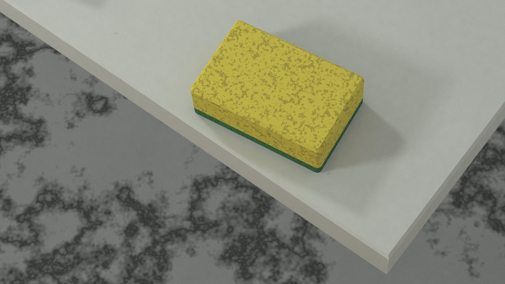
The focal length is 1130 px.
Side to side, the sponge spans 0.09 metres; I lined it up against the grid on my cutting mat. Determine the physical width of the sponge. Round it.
0.09 metres
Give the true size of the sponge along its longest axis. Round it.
0.13 metres
